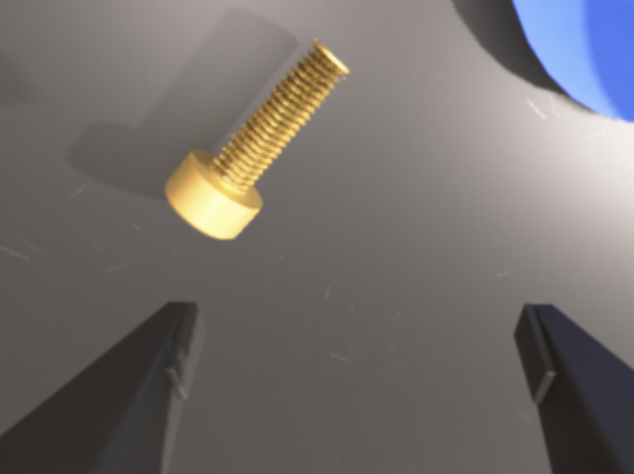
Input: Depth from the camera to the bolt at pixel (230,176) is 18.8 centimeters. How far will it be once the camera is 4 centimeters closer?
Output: 14.8 centimeters
